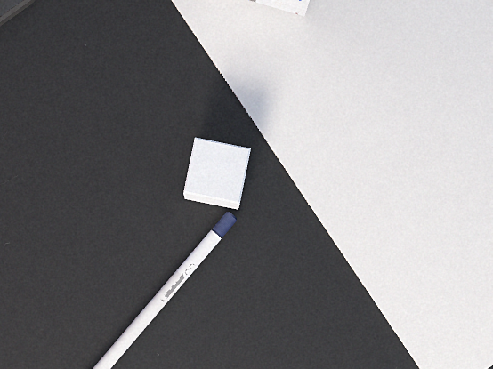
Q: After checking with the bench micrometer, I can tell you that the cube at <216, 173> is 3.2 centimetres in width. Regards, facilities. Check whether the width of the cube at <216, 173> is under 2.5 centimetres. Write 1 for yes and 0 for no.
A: 0
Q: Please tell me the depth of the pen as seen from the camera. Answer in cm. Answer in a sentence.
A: The depth is 57.4 centimetres.
